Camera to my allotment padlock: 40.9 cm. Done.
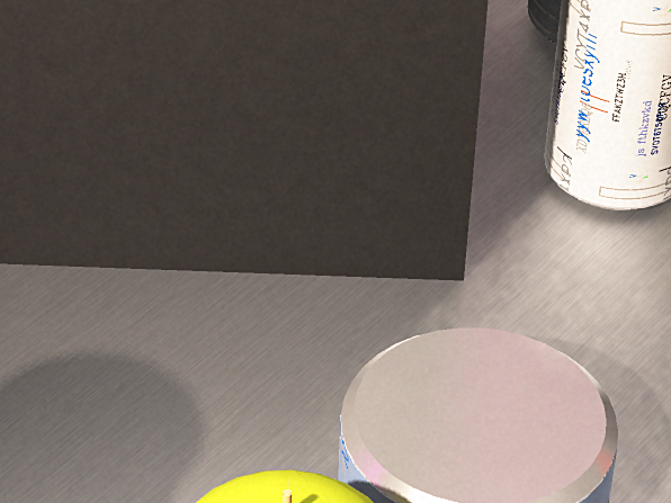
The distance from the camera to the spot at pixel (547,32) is 91.2 cm.
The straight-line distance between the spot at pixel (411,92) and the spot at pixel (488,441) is 12.4 cm.
